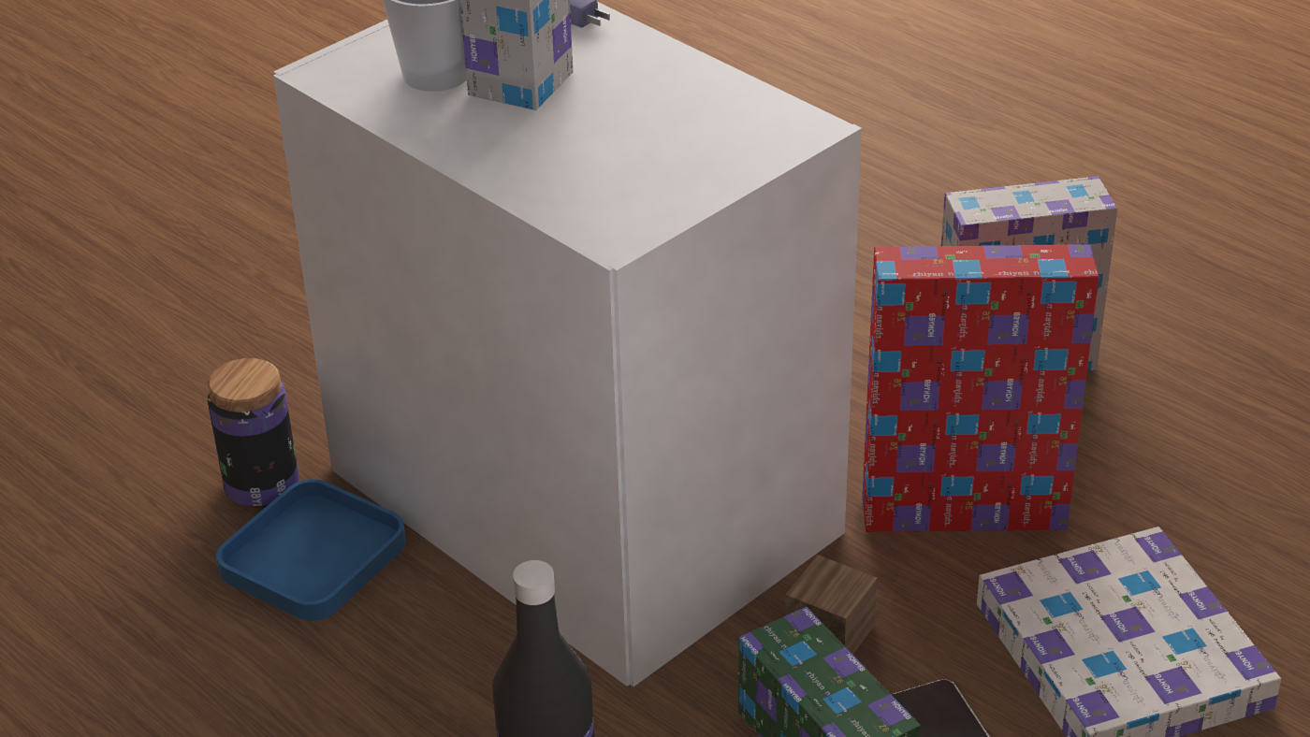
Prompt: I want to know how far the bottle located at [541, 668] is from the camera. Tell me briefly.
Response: About 1.64 m.

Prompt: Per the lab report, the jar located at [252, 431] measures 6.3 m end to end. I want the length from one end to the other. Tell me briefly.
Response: It looks closer to 0.15 m, so I'd double-check that 6.3 m.

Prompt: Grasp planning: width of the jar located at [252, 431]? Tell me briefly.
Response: My estimate is 0.07 m.

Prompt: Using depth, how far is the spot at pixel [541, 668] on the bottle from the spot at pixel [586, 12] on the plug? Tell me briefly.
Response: approx 0.62 m

